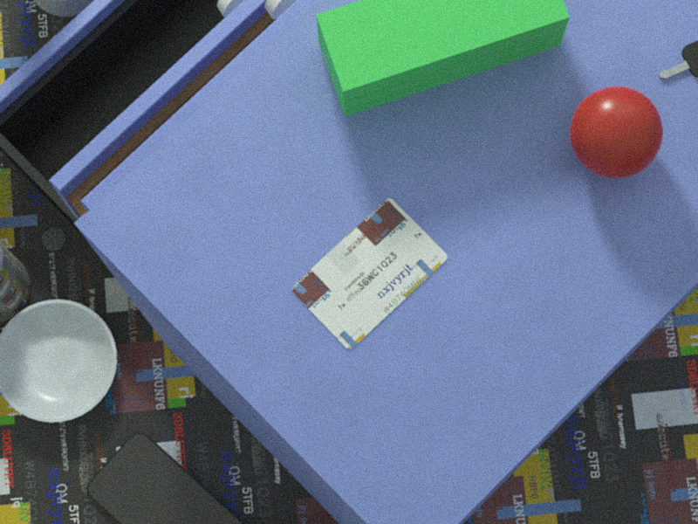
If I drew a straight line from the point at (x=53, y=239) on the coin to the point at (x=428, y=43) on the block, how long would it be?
roughly 0.613 metres
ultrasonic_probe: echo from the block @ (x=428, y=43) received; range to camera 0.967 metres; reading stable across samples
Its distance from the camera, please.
0.967 metres
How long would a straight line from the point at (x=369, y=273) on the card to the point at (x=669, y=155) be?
roughly 0.197 metres
